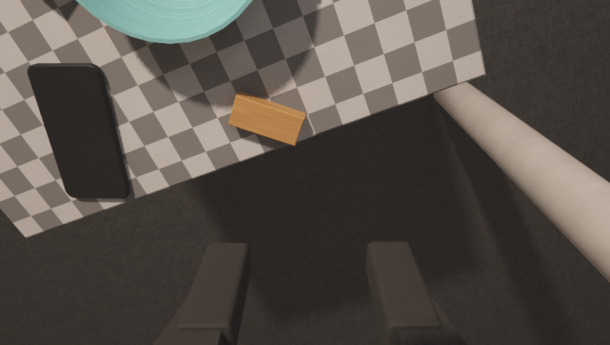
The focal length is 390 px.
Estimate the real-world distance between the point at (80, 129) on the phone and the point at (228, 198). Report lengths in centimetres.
Measured point to point, the point at (80, 129) on the phone and the point at (228, 198) are 93.5 cm apart.
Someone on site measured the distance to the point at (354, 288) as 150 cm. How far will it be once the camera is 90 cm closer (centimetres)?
Going by the figure you gave, it's 60 cm.
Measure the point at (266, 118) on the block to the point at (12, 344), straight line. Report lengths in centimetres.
The 3D distance between the point at (266, 118) on the block and the point at (12, 344) comes to 199.4 cm.
